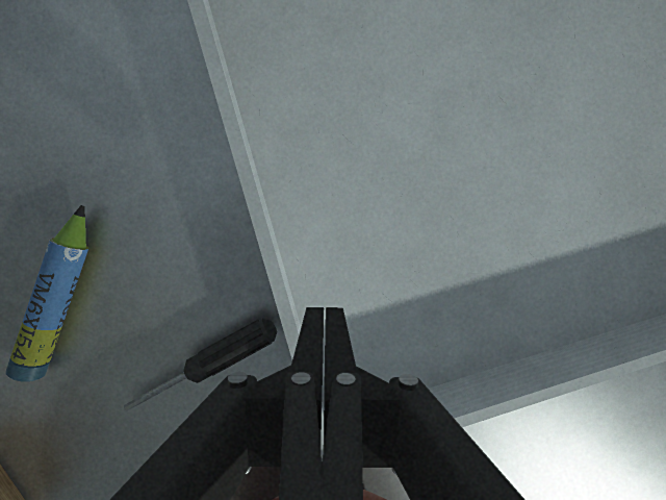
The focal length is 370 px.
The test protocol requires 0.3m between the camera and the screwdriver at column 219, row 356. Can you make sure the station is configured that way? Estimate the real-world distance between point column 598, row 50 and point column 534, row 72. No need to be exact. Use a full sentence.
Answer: In the real scene, point column 598, row 50 and point column 534, row 72 are separated by 0.04m, point to point.
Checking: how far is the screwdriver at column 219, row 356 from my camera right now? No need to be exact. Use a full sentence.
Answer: Along the camera's viewing axis, the screwdriver at column 219, row 356 is 0.18m out.
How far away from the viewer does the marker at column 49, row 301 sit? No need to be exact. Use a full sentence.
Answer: Seen from the camera, the marker at column 49, row 301 lies at a depth of 0.17m.
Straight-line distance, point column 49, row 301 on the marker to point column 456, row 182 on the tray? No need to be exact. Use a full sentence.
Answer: The vector from point column 49, row 301 on the marker to point column 456, row 182 on the tray has a length of 0.2m.
